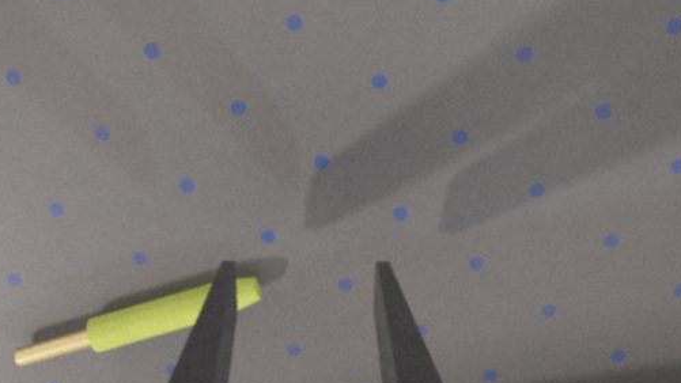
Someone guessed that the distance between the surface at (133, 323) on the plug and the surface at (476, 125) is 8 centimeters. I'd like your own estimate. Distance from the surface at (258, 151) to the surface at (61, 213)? 4.2 centimeters.
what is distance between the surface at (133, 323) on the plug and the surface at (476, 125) 7.8 centimeters.
